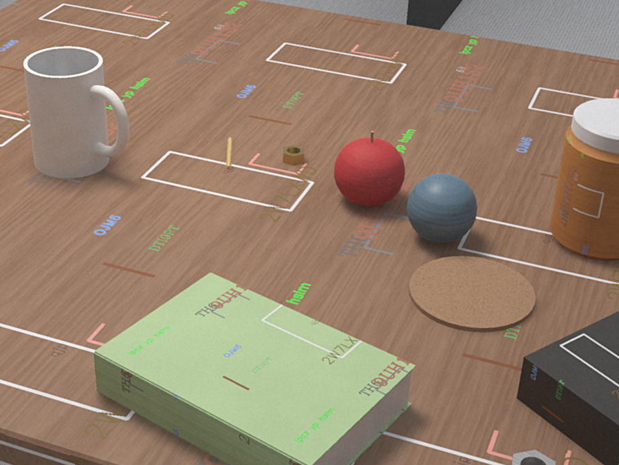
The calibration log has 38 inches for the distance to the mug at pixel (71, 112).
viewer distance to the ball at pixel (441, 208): 35 inches
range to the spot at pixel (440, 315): 32.8 inches
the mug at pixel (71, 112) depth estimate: 38 inches
